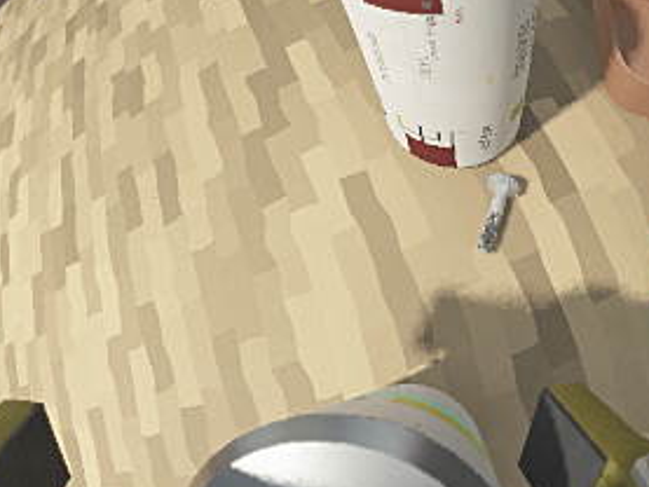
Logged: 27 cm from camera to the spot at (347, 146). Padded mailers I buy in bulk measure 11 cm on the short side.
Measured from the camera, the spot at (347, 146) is 27 cm away.
